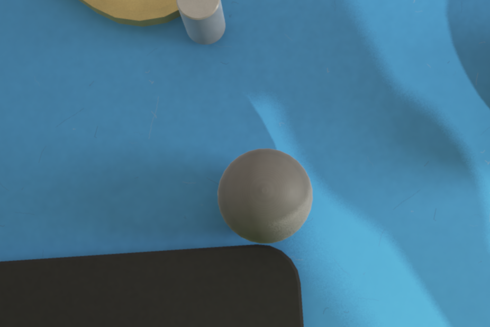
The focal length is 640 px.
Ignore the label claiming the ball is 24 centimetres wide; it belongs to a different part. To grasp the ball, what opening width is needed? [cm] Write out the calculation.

Depth ~ 36.6 cm
Opposite edges: (227, 167), (302, 224)
Apparent size = sqrt((302 - 227)**2 + (224 - 167)**2) = 94 px
True size = depth * apparent size / focal length = 36.6 * 94 / 640 = 5.4 cm
